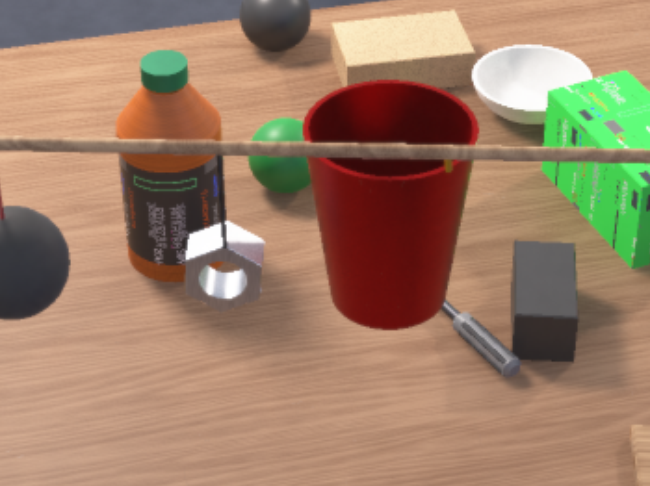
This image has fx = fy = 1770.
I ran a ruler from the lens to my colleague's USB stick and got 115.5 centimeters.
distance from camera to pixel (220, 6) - 320.6 centimeters
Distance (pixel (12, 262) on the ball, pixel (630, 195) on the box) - 46.2 centimeters
